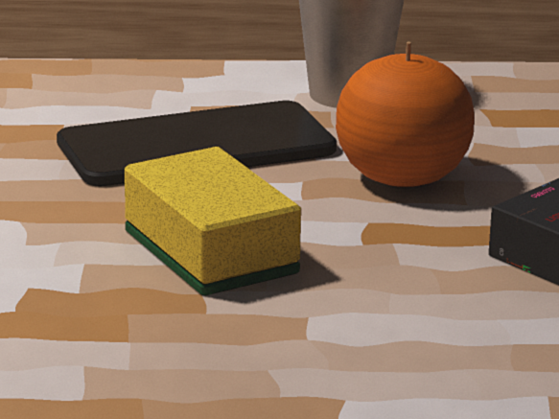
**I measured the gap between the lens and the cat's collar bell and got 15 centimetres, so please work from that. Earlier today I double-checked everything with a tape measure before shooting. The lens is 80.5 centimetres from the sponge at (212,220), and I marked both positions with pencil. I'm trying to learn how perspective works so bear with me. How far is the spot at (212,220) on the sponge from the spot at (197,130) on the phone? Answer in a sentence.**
The vector from the spot at (212,220) on the sponge to the spot at (197,130) on the phone has a length of 14.4 centimetres.

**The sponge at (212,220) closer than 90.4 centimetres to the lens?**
Yes.

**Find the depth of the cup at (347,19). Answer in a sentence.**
The distance from the camera to the cup at (347,19) is 96.3 centimetres.

